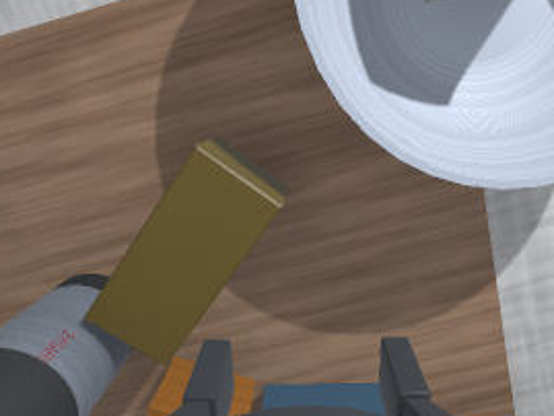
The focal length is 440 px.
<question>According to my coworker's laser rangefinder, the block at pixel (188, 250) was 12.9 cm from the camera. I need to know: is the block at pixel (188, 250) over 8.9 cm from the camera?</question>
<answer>yes</answer>
